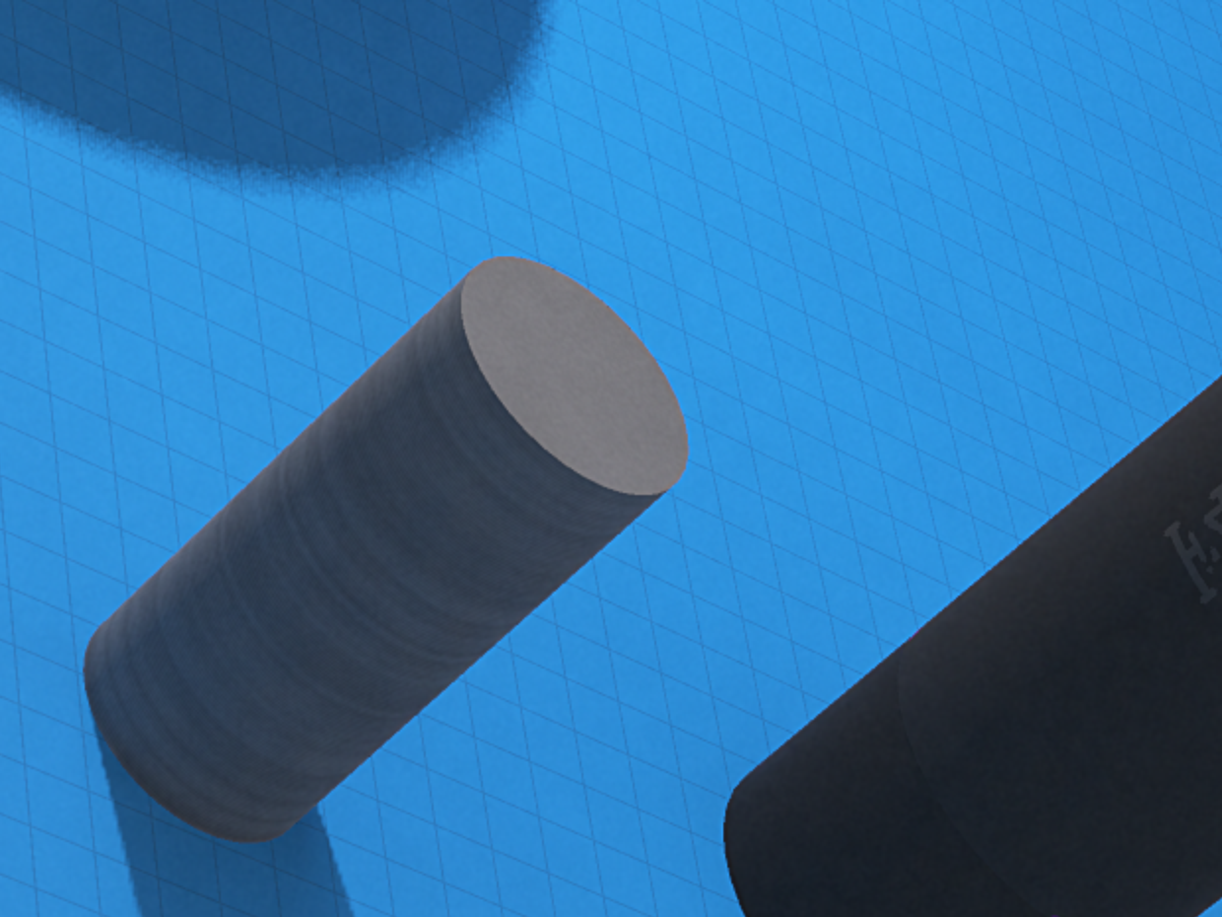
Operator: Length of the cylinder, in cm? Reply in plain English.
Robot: About 9.2 cm, I think.
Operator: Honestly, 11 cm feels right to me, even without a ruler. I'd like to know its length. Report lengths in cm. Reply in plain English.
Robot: Estimated 9.2 cm.
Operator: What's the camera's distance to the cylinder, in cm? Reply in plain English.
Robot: 73.2 cm or so.
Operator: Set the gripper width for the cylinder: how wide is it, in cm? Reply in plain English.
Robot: I'd say 3.9 cm.
